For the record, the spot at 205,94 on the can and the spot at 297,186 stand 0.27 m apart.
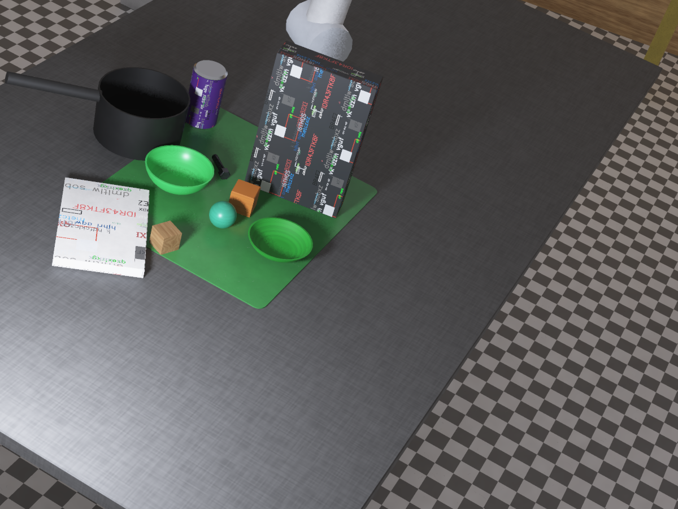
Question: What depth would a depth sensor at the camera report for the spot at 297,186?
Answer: around 2.31 m

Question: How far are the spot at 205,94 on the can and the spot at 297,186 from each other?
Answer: 0.27 m

